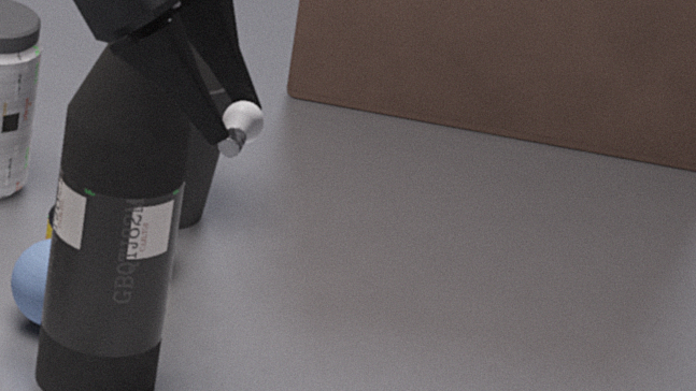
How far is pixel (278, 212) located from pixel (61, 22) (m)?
0.32
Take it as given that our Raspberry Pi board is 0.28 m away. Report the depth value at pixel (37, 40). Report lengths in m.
2.03
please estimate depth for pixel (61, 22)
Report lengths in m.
2.34
